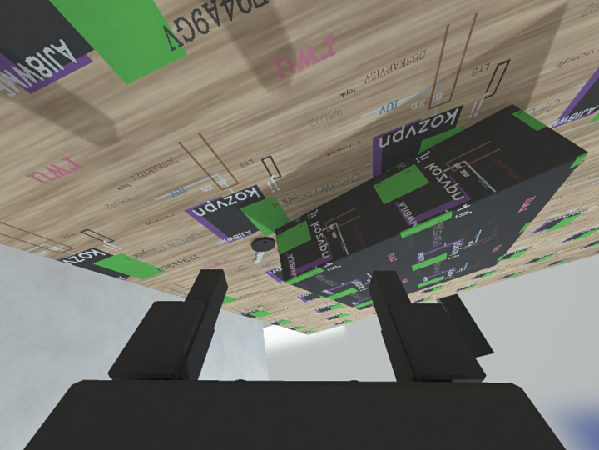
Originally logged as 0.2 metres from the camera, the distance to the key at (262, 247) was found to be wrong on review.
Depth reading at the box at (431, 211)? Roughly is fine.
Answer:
The camera is 0.15 metres from the box at (431, 211).
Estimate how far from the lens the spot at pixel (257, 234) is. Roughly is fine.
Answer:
The camera is 0.22 metres from the spot at pixel (257, 234).
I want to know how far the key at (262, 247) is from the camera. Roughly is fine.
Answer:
Approximately 0.23 metres.
